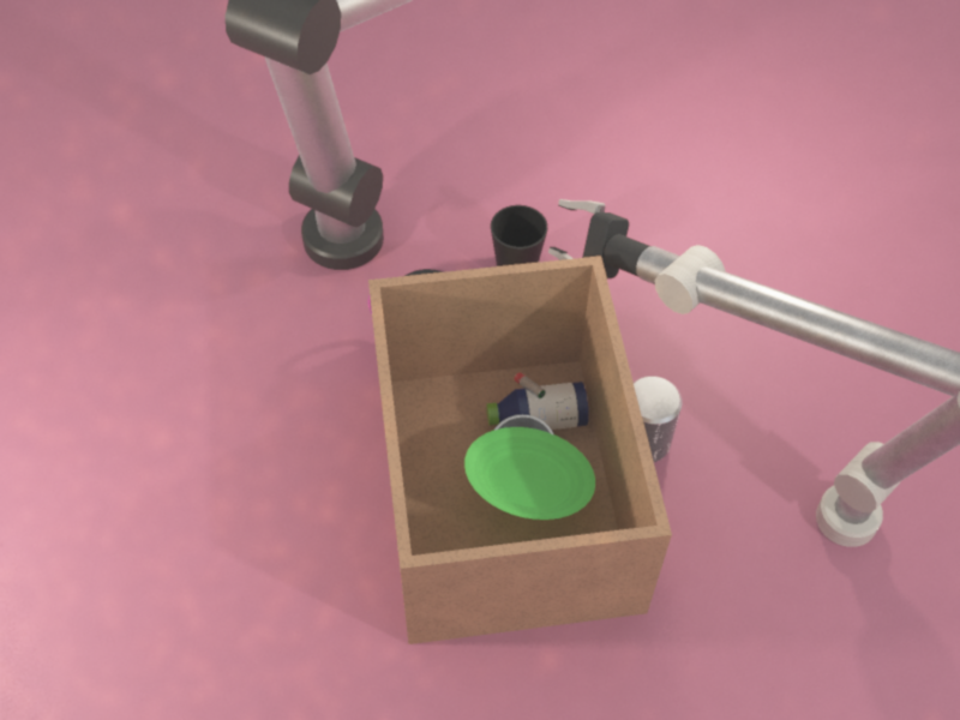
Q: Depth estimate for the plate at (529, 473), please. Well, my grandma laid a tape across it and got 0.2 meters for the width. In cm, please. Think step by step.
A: Real size ≈ 20.0 cm (your figure)
Edge pixels: (465, 457), (594, 489)
Apparent size = √((594 - 465)² + (489 - 457)²) = 133 px
Focal length ≈ 1200 px
Depth = focal length × real size / apparent size = 1200 × 20.0 / 133 = 180.5 cm
